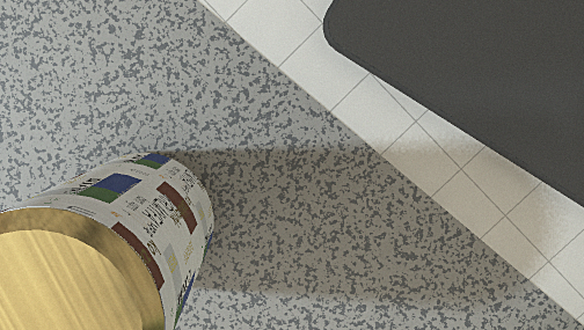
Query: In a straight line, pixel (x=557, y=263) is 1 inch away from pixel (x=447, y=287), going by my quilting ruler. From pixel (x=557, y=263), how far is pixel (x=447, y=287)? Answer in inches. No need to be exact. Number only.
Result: 1
